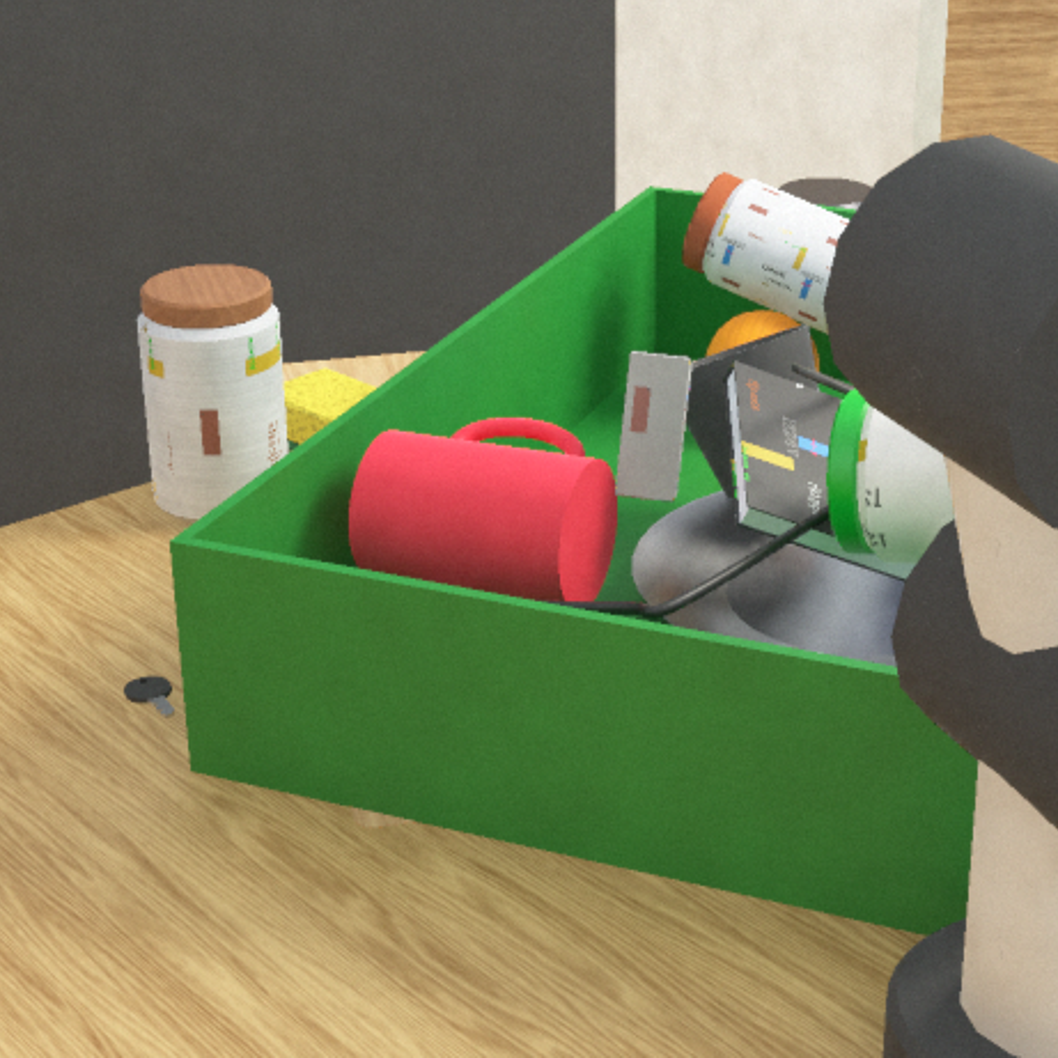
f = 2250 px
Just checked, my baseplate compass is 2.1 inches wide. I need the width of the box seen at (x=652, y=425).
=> It's about 1.2 inches across.
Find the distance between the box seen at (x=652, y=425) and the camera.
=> 44.3 inches from the camera.
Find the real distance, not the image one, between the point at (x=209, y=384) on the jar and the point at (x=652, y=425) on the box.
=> Roughly 11.3 inches in a straight line.
